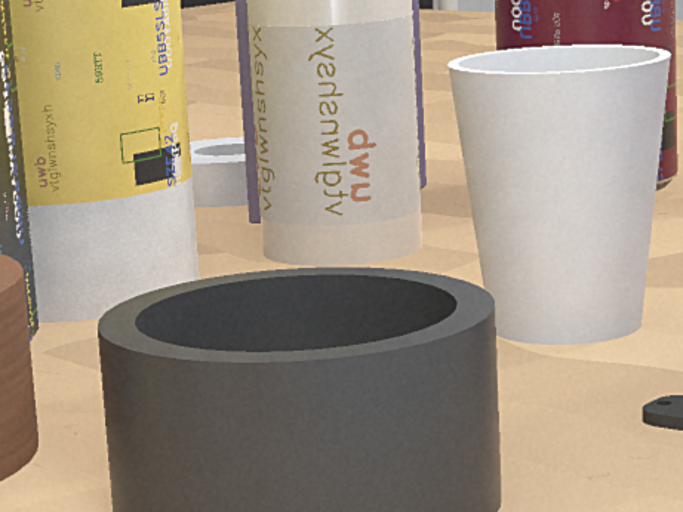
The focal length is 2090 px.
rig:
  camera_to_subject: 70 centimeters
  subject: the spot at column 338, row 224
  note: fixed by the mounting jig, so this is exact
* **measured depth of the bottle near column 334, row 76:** 69 centimeters
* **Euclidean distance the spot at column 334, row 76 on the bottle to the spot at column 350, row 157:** 2.8 centimeters
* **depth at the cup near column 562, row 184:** 57 centimeters
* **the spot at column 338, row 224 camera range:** 70 centimeters
